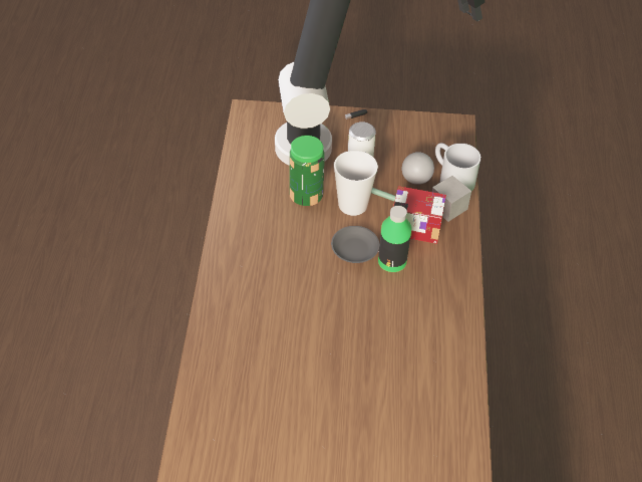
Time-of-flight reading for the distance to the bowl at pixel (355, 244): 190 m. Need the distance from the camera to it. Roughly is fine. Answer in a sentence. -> 190 m can't be right. It looks like about 187 centimetres.
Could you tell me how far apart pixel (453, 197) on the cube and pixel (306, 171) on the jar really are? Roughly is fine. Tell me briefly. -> Estimated: 30 centimetres.
